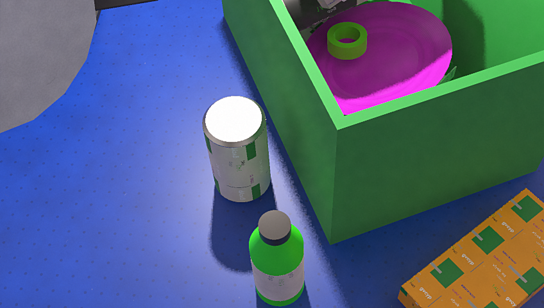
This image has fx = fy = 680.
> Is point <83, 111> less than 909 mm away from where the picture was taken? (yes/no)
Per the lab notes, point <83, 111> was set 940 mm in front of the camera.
no
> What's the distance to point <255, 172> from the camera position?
798 mm
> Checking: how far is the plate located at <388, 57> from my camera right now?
890 mm
